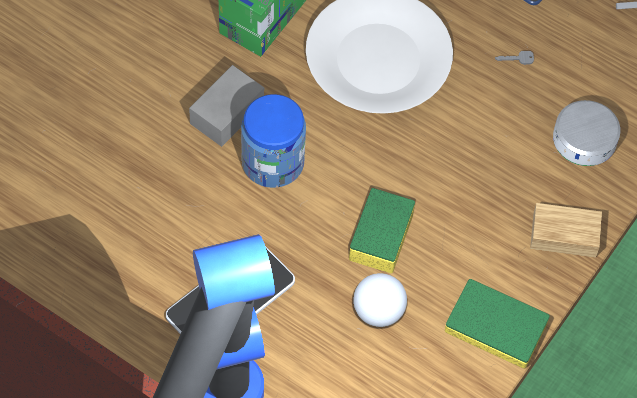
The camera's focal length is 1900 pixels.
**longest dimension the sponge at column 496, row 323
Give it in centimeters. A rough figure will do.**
11 cm

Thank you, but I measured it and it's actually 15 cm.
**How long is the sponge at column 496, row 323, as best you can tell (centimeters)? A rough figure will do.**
15 cm

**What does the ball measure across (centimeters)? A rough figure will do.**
9 cm

